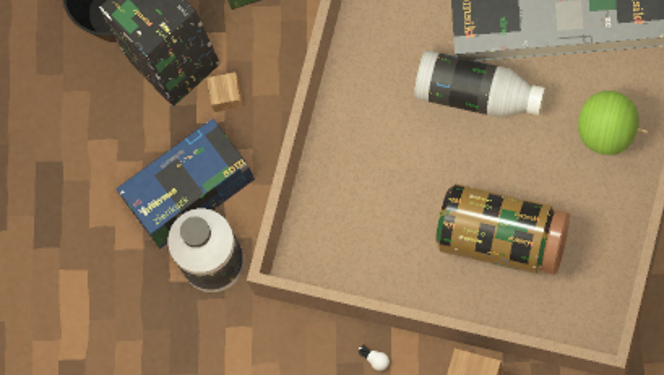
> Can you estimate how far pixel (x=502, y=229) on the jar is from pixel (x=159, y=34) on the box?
0.4 m
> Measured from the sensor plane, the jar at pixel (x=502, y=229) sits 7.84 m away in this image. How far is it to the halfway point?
3.92 m
